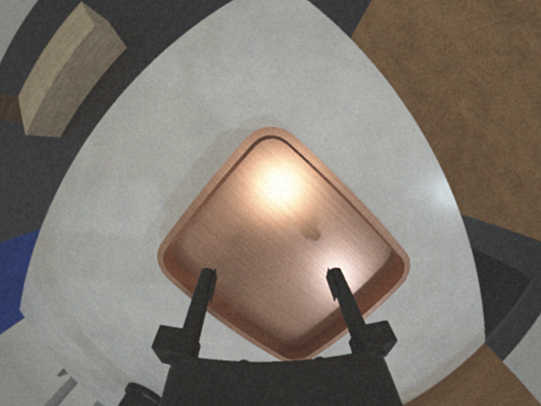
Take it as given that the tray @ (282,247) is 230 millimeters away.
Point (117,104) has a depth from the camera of 214 millimeters.
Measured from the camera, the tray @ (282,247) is 230 millimeters away.
